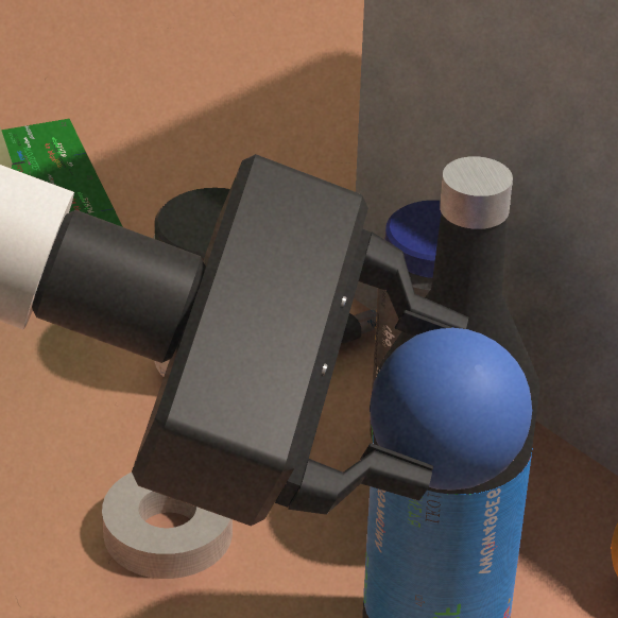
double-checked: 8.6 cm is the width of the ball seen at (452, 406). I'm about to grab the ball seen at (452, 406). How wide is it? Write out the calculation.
Real size ≈ 8.6 cm, as given
Answer: 8.6 cm
